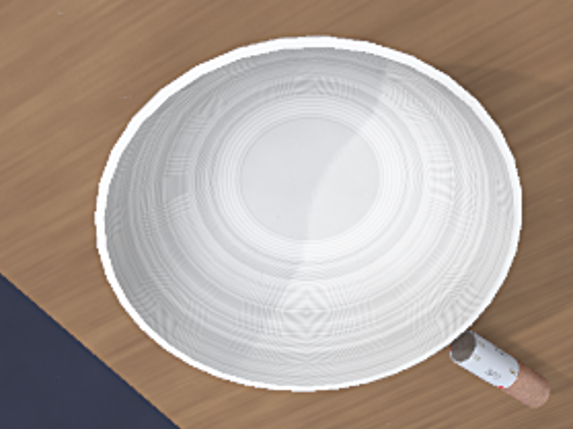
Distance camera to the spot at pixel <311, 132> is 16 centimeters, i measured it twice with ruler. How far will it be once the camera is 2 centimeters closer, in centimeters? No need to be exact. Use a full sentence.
That comes to 14 centimeters.
